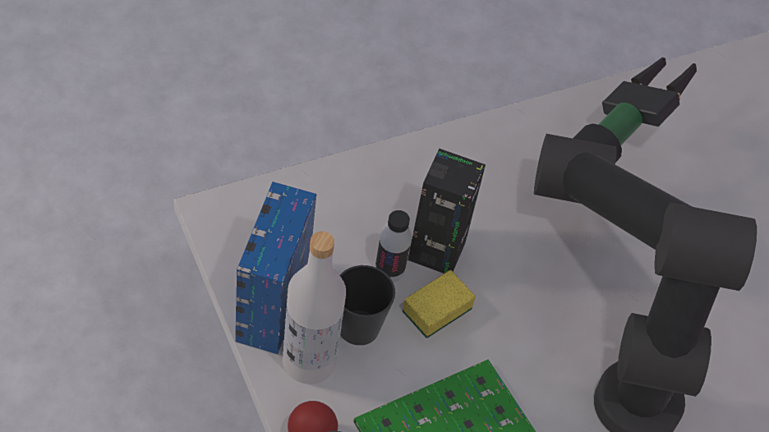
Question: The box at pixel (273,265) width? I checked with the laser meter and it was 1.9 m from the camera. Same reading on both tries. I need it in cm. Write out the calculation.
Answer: Distance ≈ 190.0 cm, as given
Opposite edges: (241, 256), (294, 273)
Apparent size = √((294 - 241)² + (273 - 256)²) = 56 px
Focal length ≈ 1430 px
Actual size = distance × apparent size / focal length = 190.0 × 56 / 1430 = 7.4 cm
